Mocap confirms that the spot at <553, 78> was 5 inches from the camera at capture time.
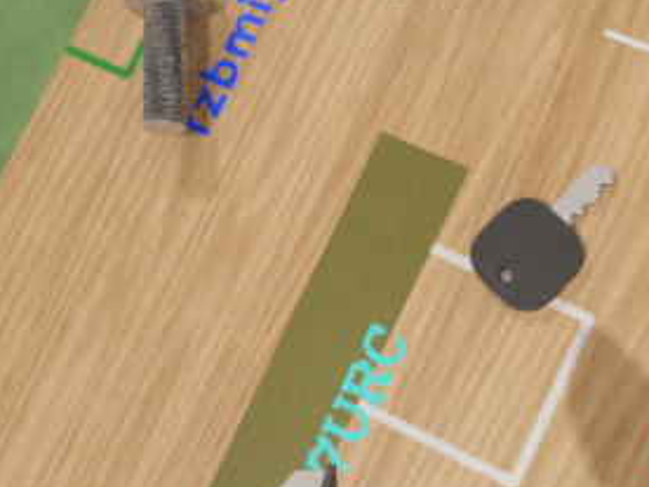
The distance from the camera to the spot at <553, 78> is 5 inches.
